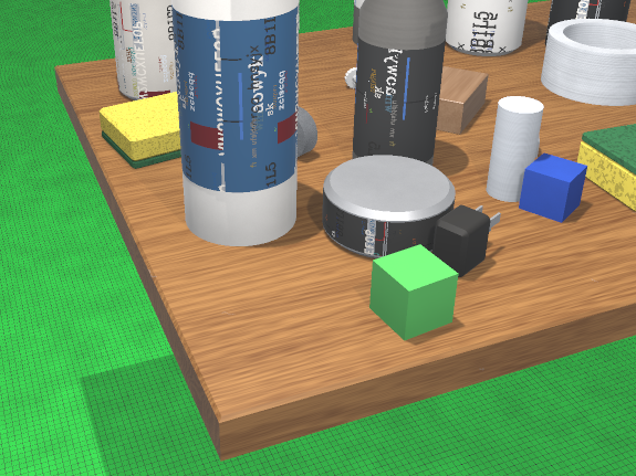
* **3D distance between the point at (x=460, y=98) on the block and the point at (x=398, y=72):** 13.1 cm
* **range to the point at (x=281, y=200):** 52.4 cm
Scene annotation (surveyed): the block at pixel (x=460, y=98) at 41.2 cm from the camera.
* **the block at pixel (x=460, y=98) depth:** 41.2 cm
